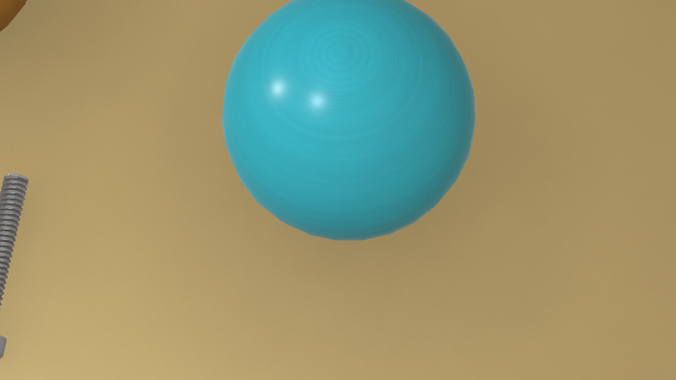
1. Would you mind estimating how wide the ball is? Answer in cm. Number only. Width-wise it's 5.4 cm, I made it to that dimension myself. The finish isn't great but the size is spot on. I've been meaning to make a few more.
5.4
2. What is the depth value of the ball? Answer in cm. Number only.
21.9
